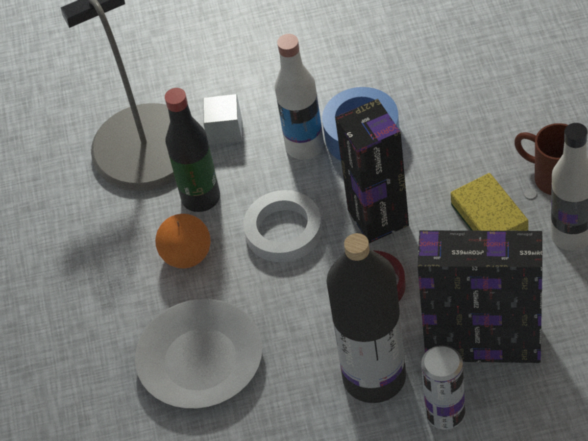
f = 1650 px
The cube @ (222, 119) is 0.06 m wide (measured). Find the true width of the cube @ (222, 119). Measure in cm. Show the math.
Actual size = 6.0 cm, as given
There's nothing to calculate: the width is 6.0 cm.
